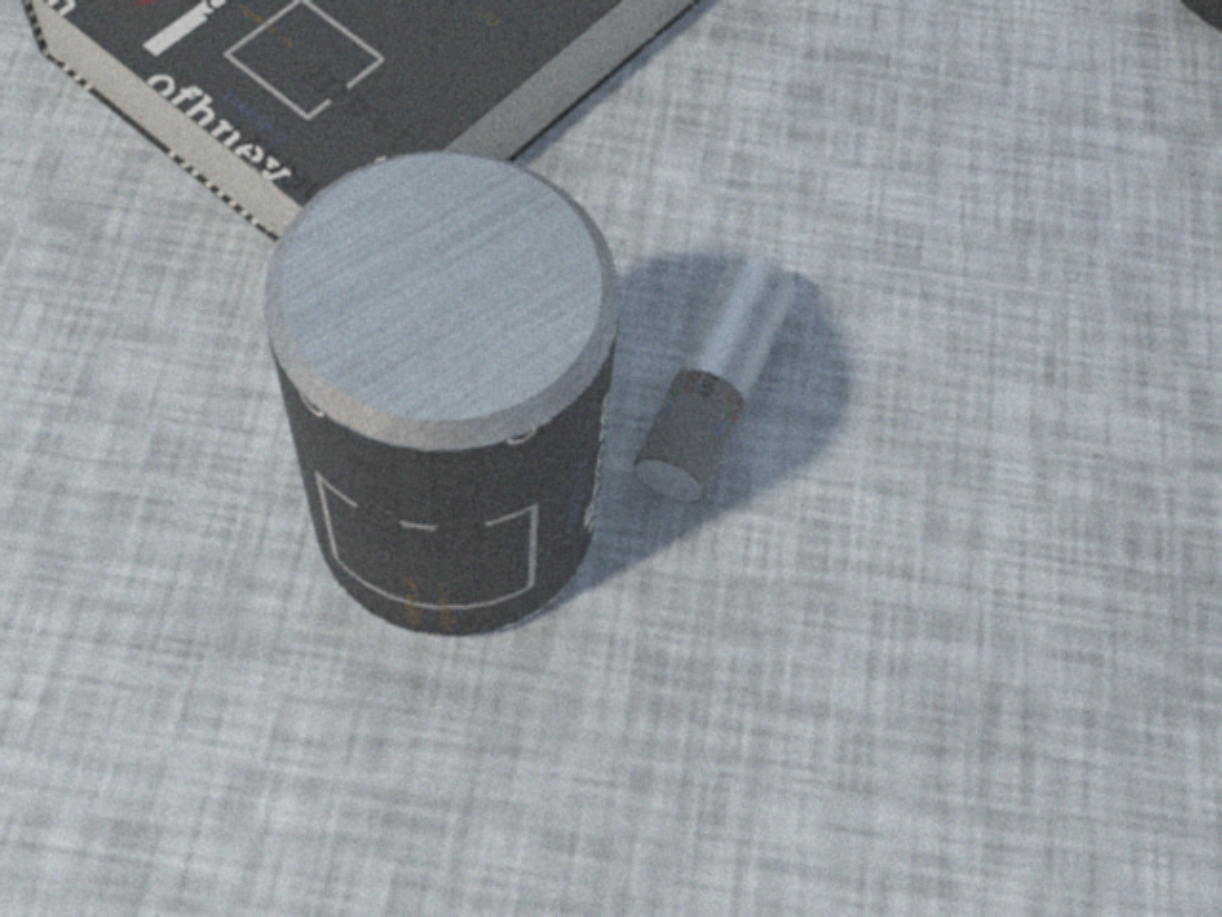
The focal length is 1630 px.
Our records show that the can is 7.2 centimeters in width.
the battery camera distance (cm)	43
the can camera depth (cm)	32.2
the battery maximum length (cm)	7.2
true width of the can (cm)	7.2
